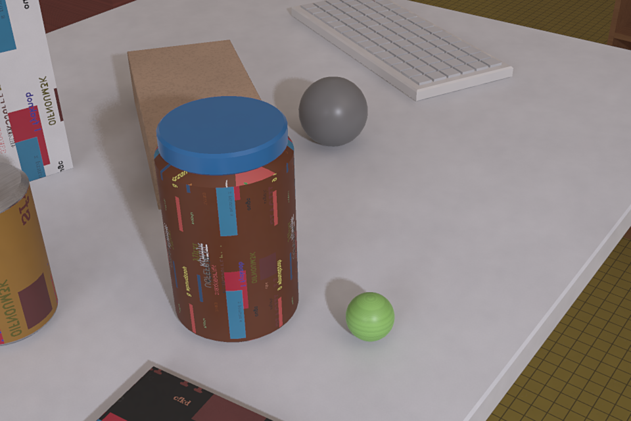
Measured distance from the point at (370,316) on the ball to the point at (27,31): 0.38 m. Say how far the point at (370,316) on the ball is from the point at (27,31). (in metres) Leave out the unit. 0.38
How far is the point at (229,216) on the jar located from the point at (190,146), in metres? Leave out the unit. 0.048
